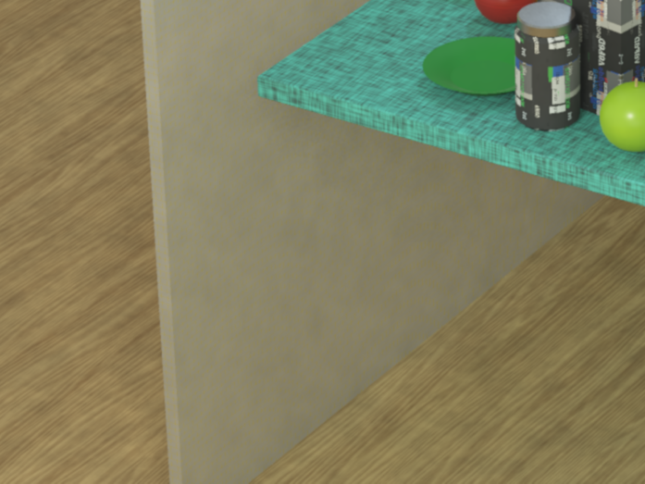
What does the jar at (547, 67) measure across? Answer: 0.07 metres
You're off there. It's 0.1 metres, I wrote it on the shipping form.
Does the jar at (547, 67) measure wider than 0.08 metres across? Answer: yes
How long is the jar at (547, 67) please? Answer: 0.2 metres
